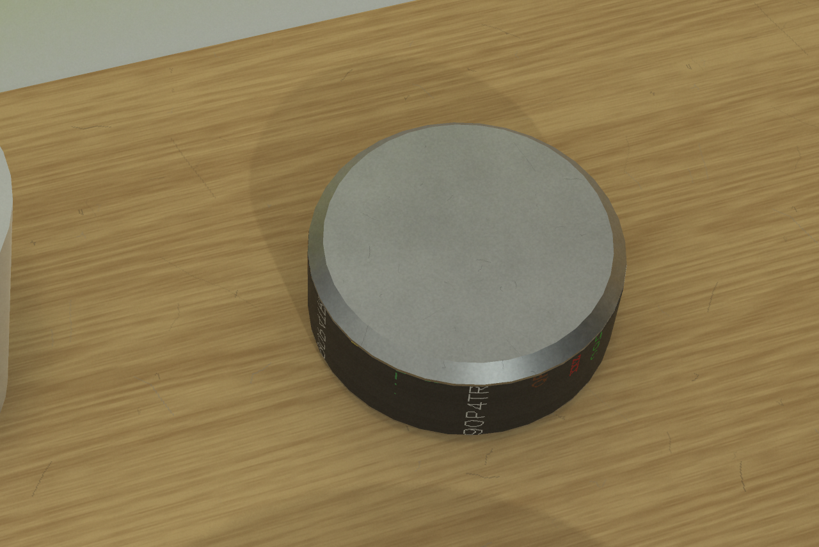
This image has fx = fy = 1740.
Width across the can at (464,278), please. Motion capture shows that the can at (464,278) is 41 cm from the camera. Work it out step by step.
Depth ≈ 41.0 cm (your figure)
Edge pixels: (307, 273), (623, 285)
Apparent size = √((623 − 307)² + (285 − 273)²) = 316 px
Physical size = depth × apparent size / focal length = 41.0 × 316 / 1740 = 7.4 cm
